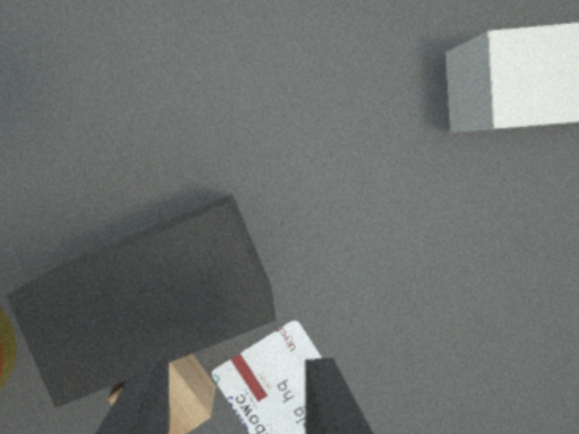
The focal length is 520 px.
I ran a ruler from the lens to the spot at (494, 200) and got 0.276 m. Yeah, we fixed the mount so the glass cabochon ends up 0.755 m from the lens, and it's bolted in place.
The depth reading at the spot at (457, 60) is 0.25 m.
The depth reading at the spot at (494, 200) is 0.276 m.
